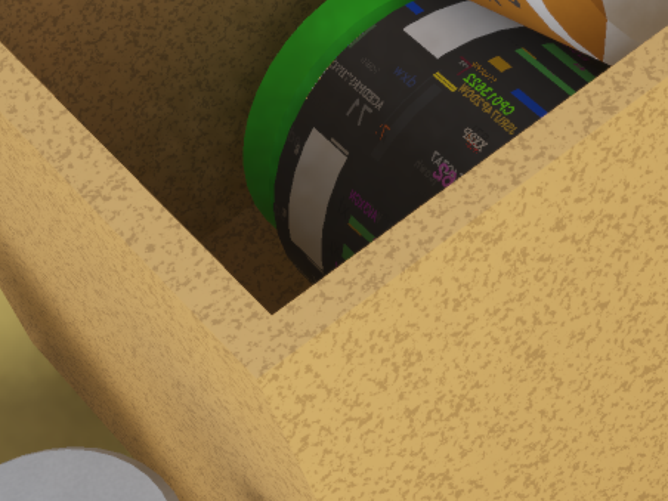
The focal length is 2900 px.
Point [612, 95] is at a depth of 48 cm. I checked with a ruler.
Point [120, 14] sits 67 cm from the camera.
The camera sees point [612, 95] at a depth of 48 cm.
